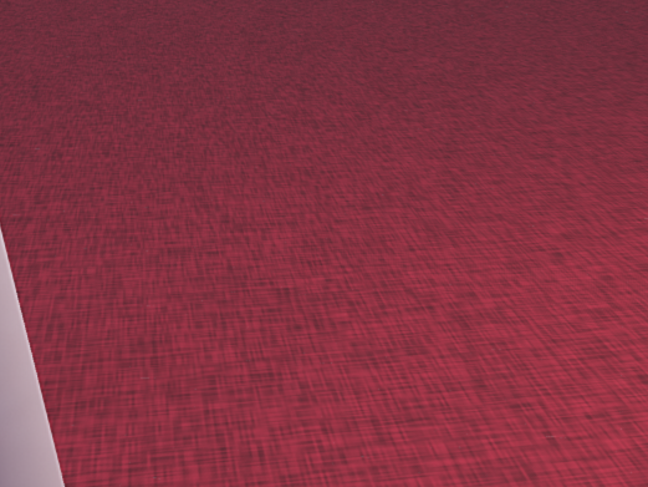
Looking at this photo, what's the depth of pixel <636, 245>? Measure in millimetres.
1356 millimetres

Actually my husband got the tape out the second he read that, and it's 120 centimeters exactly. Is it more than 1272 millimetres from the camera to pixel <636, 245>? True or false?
false

